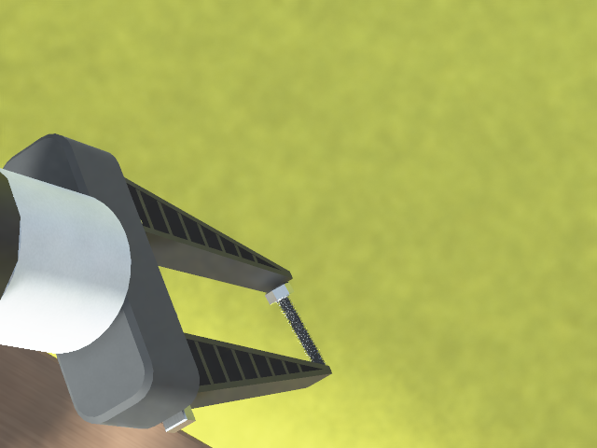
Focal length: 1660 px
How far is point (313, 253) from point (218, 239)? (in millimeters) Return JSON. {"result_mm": 1277}
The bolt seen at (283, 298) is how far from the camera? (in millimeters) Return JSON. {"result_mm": 638}
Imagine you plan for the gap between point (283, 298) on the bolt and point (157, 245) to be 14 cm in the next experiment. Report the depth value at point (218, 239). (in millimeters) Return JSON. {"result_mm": 602}
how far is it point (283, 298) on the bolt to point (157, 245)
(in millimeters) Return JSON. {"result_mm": 86}
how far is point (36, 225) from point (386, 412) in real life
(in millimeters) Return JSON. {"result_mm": 1414}
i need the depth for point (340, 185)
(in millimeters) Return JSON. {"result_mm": 1889}
